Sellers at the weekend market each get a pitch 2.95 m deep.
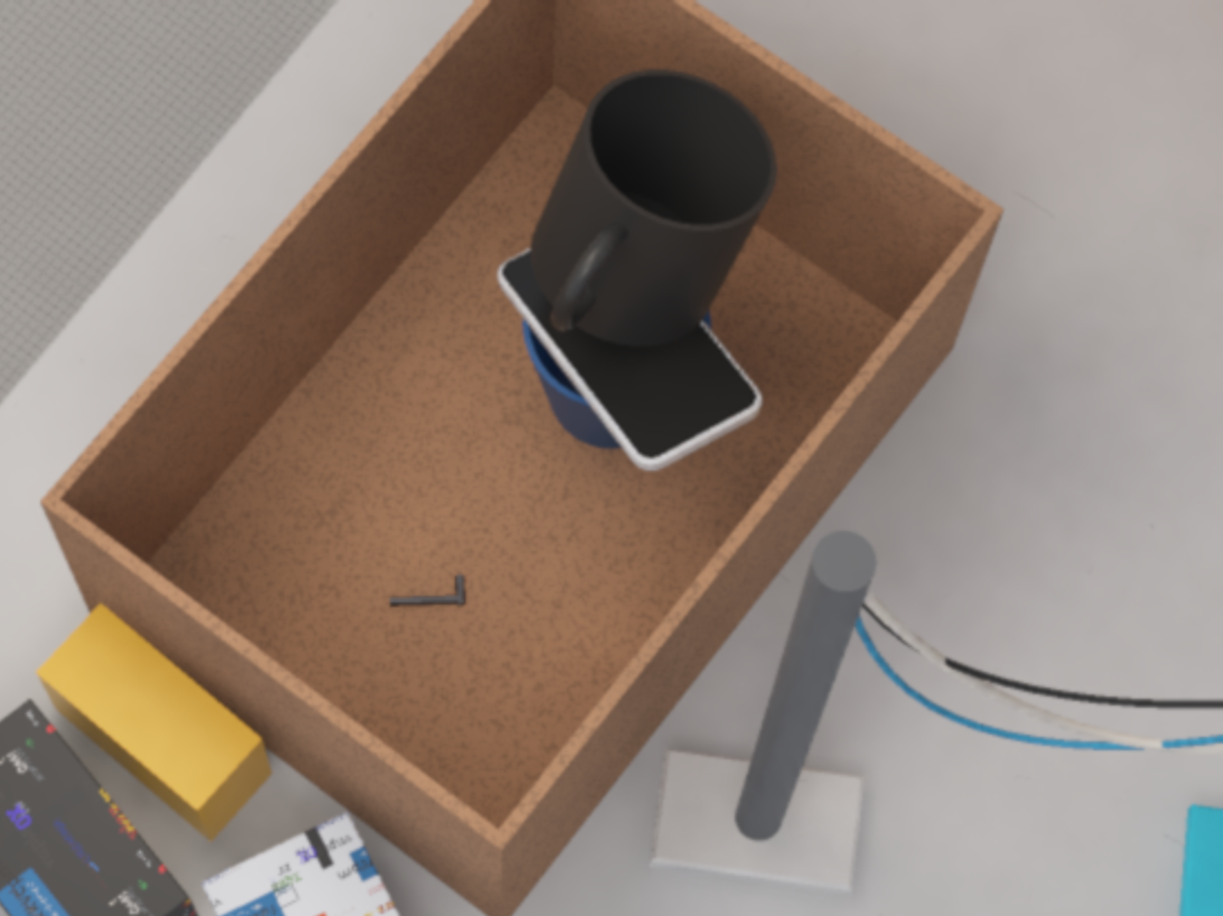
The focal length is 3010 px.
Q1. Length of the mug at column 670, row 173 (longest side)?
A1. 0.13 m

